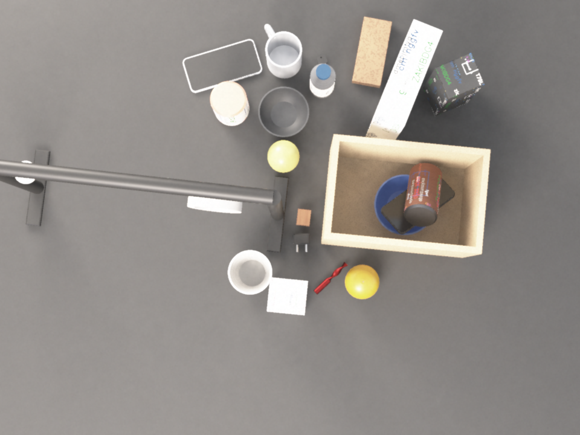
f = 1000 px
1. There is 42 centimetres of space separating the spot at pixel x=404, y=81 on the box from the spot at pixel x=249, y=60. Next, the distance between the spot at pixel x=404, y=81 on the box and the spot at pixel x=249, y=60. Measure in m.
0.42 meters
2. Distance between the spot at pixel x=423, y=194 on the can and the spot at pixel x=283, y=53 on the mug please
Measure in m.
Around 0.46 meters
